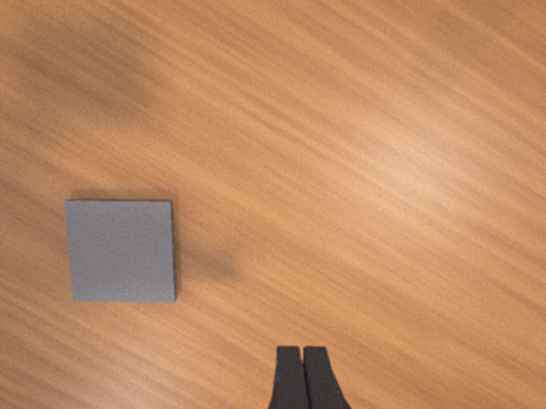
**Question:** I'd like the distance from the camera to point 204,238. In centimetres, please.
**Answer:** 20 centimetres

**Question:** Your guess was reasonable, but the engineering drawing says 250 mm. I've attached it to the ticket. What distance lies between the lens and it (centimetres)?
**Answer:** 25 centimetres

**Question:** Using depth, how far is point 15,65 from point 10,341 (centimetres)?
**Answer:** 18.5 centimetres

